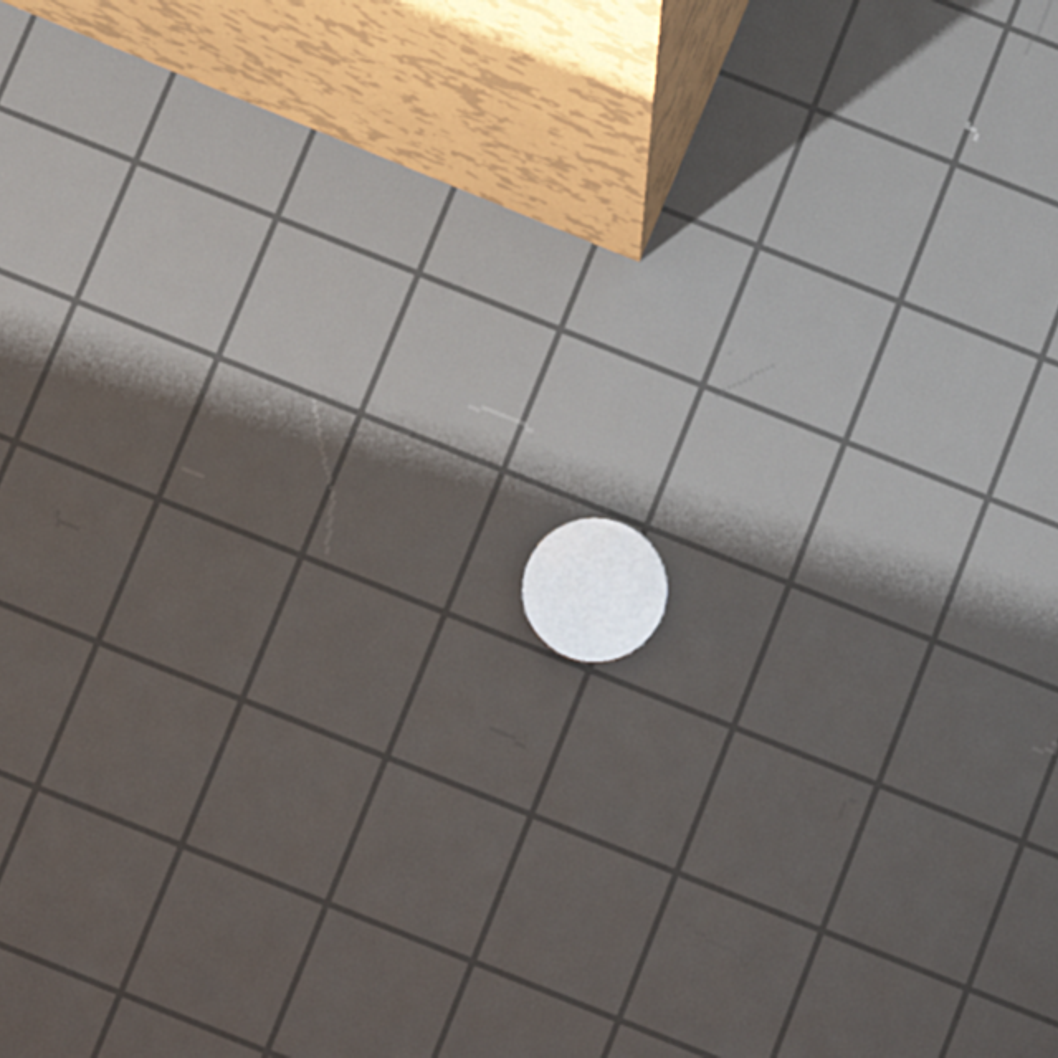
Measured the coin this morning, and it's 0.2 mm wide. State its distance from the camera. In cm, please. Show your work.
0.2 mm can't be right, so I'll go by the picture.
Physical span ~ 1.9 cm
Edges: (521, 590), (667, 590)
Span in pixels = 667 - 521 = 146 px
Focal length ~ 2810 px
Depth = focal length * physical span / span in pixels = 2810 * 1.9 / 146 = 36.6 cm
